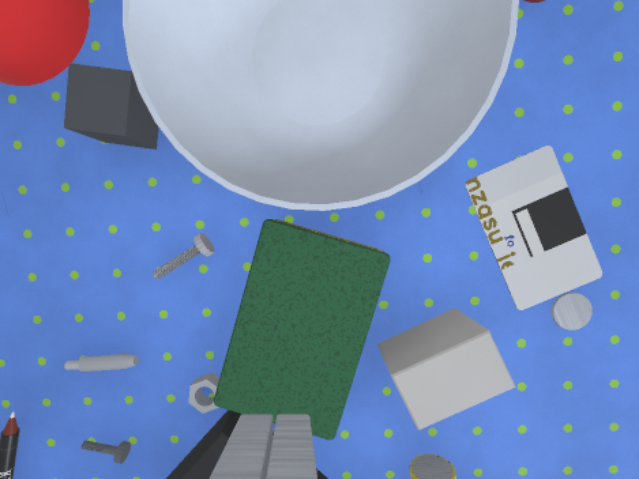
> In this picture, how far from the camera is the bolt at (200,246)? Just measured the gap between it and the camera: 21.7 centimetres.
21.7 centimetres
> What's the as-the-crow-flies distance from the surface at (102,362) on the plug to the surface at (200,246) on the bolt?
11 centimetres
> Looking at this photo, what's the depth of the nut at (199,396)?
23.4 centimetres
